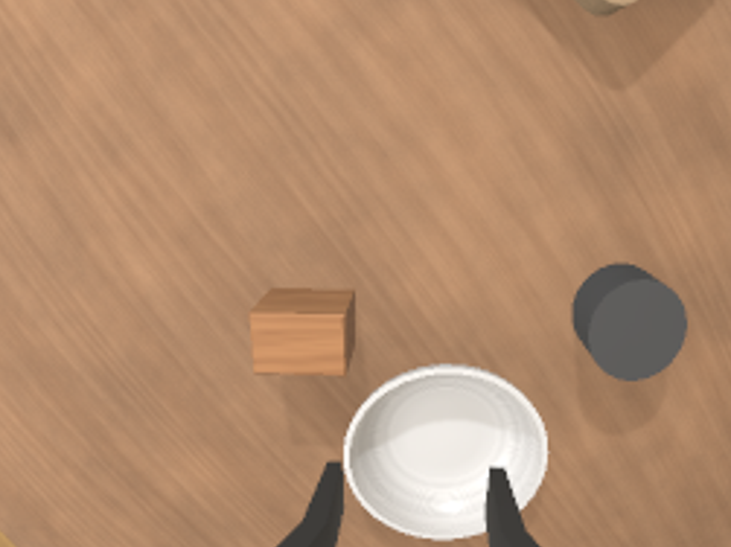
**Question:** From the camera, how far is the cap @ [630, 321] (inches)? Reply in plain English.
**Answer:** Roughly 9.3 inches from the viewpoint.

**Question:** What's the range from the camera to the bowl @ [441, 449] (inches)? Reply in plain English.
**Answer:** 11.4 inches.

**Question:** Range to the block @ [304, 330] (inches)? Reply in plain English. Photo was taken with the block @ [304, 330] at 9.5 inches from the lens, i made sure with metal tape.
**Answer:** It's 9.5 inches, as stated.

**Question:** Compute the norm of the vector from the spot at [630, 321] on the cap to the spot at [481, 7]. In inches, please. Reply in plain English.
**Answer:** Straight line: 6.3 inches.

